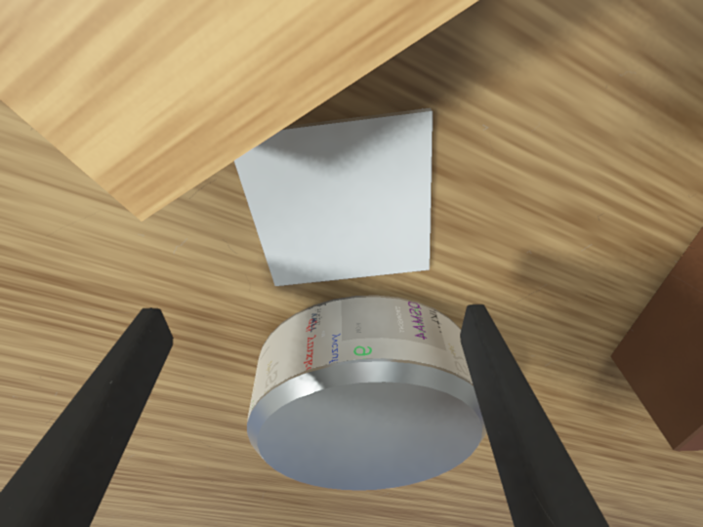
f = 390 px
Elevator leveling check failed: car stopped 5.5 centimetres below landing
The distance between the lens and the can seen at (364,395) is 11 centimetres.
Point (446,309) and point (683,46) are 10 centimetres apart.
